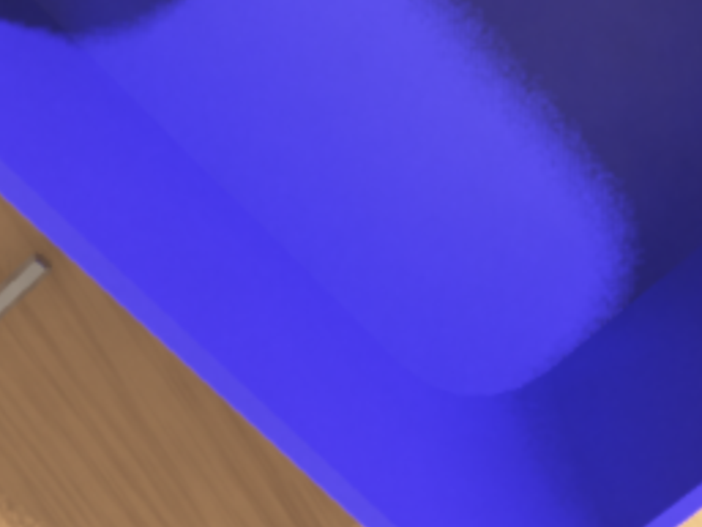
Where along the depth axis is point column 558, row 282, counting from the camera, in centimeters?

approx. 21.9 cm

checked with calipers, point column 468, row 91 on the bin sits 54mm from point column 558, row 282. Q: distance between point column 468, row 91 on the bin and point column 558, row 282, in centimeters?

5.4 cm

